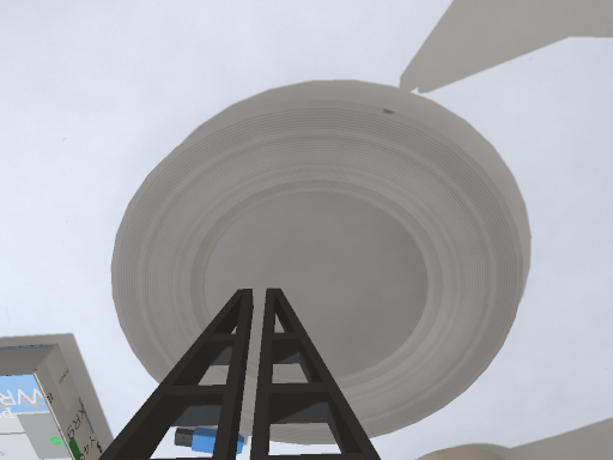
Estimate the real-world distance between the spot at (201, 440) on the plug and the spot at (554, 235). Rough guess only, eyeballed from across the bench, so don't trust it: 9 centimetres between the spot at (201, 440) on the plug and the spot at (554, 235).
25 centimetres.
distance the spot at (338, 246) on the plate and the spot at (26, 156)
15.9 centimetres.
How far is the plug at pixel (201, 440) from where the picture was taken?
28.9 centimetres.
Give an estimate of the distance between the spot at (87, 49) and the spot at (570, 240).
25.3 centimetres.
